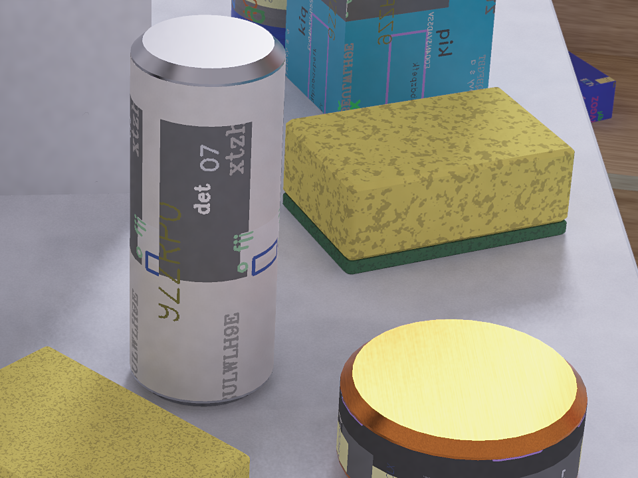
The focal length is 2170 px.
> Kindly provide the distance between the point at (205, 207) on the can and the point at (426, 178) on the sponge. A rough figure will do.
15 cm
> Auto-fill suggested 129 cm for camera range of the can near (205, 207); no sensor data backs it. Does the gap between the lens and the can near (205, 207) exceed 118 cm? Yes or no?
no
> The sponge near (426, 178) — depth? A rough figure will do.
86 cm
